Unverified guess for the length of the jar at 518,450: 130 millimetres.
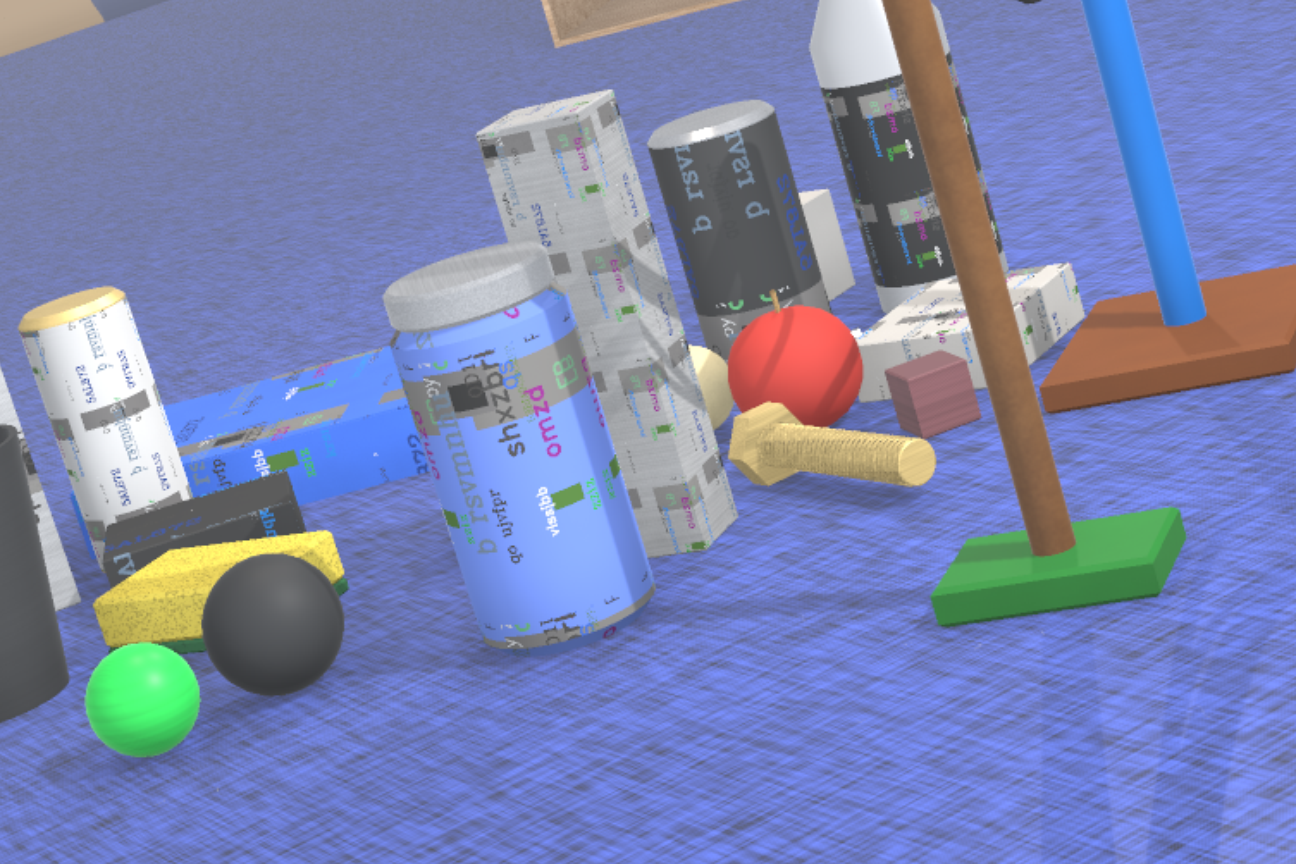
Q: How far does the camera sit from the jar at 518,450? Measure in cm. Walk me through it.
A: Physical span ~ 15.7 cm
Opposite edges: (458, 254), (580, 645)
Span in pixels = sqrt((580 - 458)**2 + (645 - 254)**2) = 410 px
Focal length ~ 3040 px
Depth = focal length * physical span / span in pixels = 3040 * 15.7 / 410 = 116.4 cm
